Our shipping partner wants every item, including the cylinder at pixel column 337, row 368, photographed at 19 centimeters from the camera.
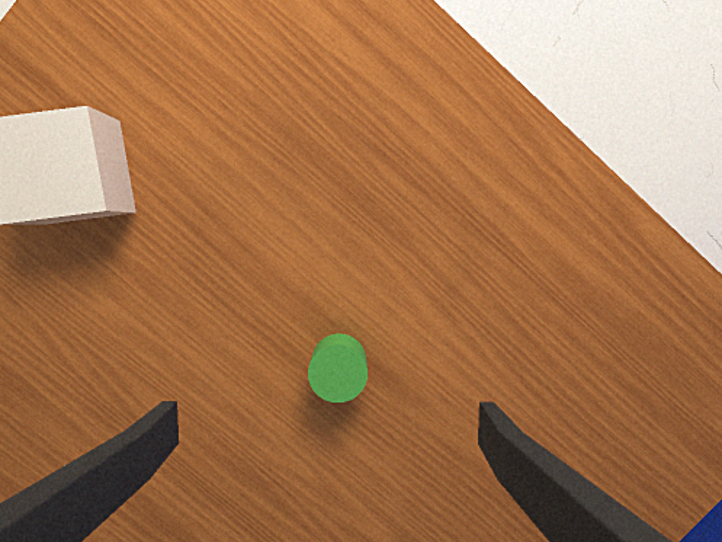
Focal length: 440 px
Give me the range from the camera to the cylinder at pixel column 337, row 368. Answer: About 21.2 centimeters from the camera.
